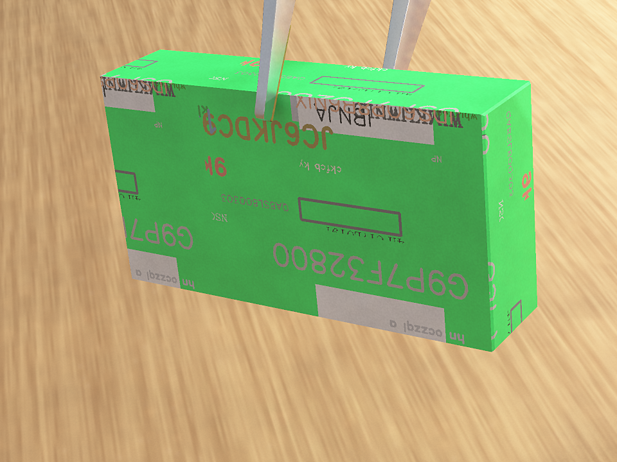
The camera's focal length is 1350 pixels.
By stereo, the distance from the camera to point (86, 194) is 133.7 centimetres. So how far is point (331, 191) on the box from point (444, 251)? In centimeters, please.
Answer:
6.6
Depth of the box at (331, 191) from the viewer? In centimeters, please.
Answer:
67.6
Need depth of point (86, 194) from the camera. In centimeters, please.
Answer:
133.7
